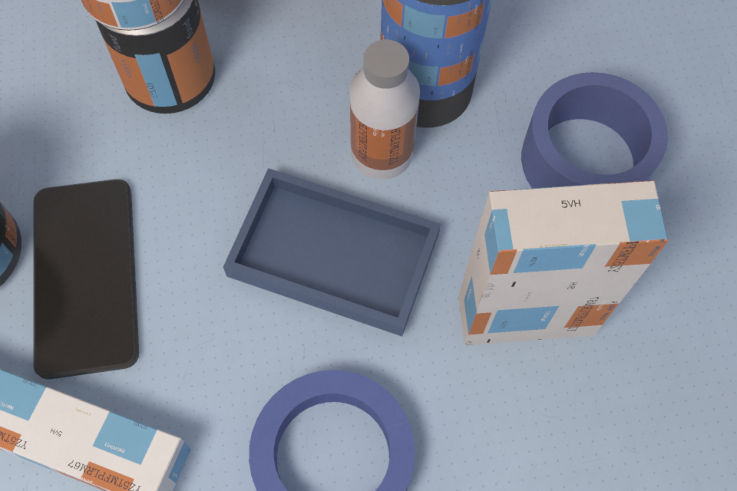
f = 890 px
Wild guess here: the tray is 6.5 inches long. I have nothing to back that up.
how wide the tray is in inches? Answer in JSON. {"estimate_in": 3.4}
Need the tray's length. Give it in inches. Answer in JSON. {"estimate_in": 5.4}
